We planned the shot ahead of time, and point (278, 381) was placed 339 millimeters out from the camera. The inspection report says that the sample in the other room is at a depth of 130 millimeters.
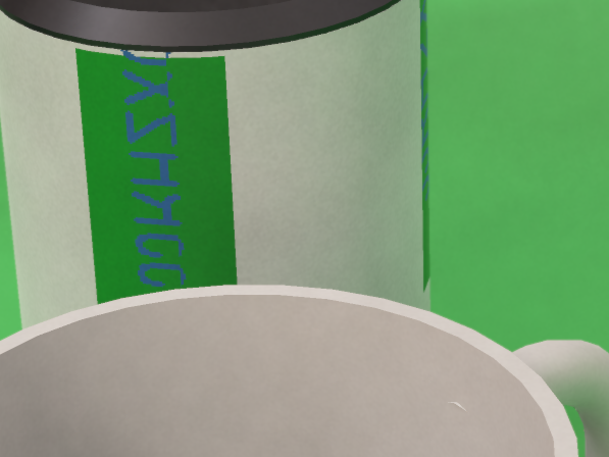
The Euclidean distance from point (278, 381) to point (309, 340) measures 9 millimeters.
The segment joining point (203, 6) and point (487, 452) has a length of 83 millimeters.
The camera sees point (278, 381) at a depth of 339 millimeters.
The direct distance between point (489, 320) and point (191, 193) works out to 139 millimeters.
